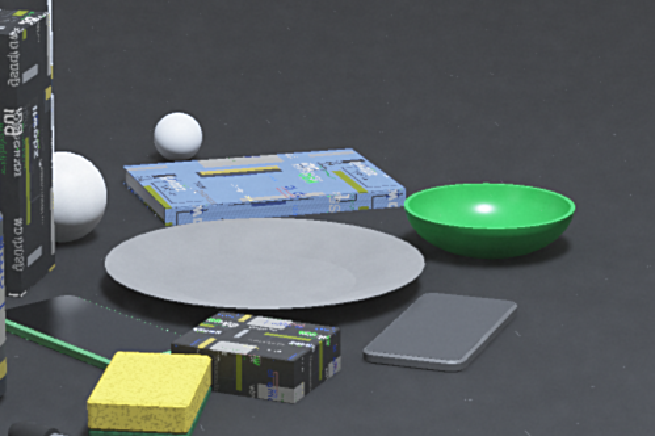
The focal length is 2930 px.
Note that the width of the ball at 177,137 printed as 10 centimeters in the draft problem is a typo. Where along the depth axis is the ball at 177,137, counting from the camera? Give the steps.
Physical size ≈ 3.8 cm
Opposite edges: (161, 153), (194, 121)
Size in the image = √((194 - 161)² + (153 - 121)²) = 46 px
Distance = focal length × physical size / size in the image = 2930 × 3.8 / 46 = 242.0 cm
